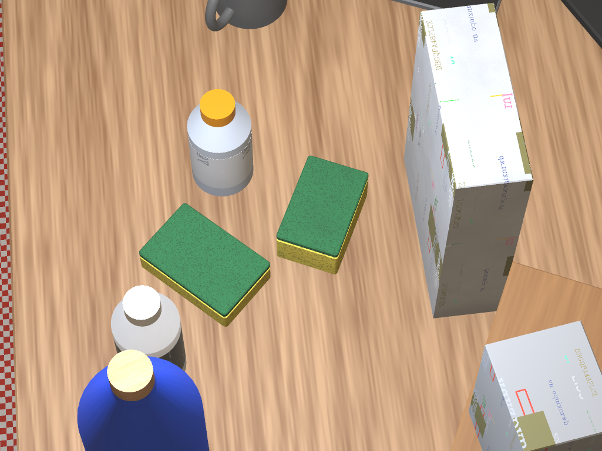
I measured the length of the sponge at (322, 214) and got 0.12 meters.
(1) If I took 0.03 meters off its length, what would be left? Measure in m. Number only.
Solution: 0.09
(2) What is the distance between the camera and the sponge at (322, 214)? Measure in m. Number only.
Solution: 1.85
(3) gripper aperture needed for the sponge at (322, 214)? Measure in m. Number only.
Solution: 0.08
